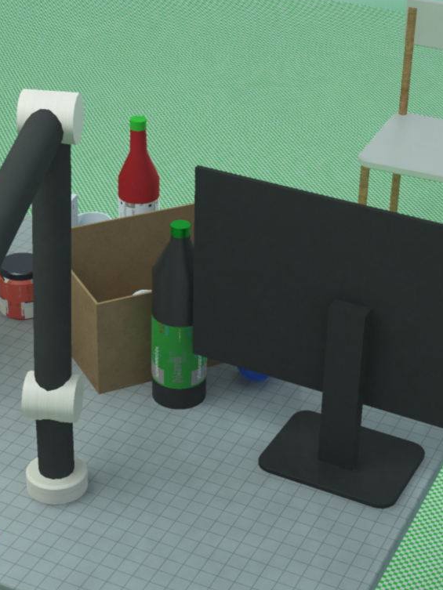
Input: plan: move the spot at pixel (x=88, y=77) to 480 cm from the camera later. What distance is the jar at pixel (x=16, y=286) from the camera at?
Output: 236 cm
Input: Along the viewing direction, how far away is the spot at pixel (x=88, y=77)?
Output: 592 cm
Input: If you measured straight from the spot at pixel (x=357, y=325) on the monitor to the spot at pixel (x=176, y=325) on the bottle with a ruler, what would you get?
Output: 32 cm
